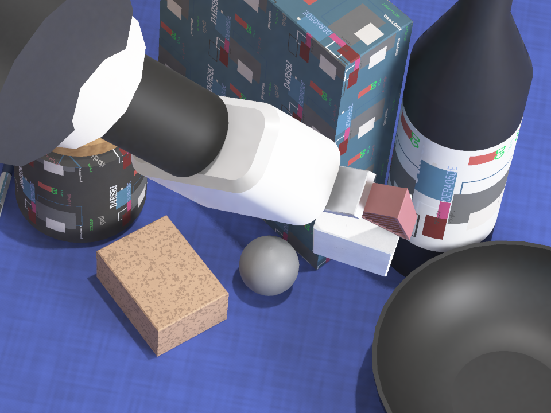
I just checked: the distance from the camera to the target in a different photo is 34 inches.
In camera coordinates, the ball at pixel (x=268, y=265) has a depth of 55 inches.
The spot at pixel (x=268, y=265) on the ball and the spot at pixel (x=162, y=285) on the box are 2.8 inches apart.
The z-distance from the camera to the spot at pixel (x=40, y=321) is 55.3 inches.
